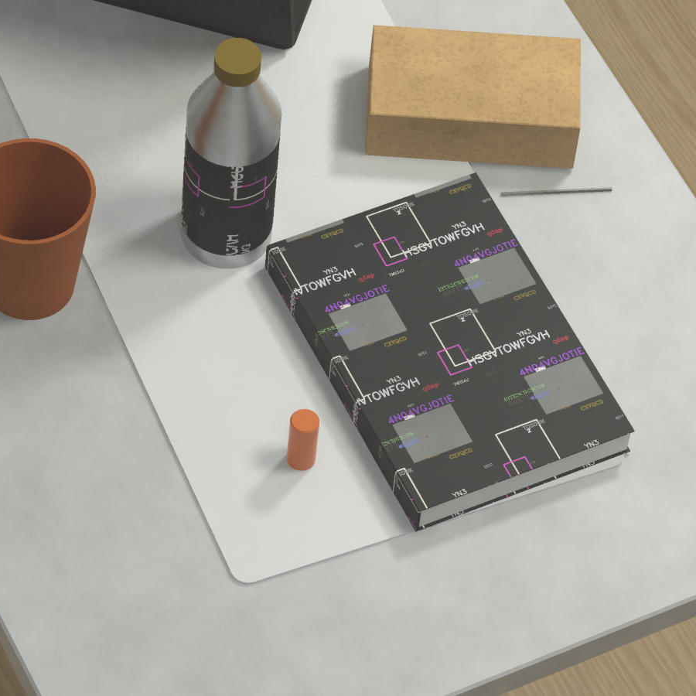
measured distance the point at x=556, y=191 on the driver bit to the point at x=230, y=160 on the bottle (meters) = 0.27
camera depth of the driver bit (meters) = 2.77
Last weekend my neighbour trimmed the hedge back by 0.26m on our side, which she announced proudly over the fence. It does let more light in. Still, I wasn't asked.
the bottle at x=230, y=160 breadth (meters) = 0.06
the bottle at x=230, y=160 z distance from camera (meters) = 2.63
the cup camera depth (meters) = 2.71
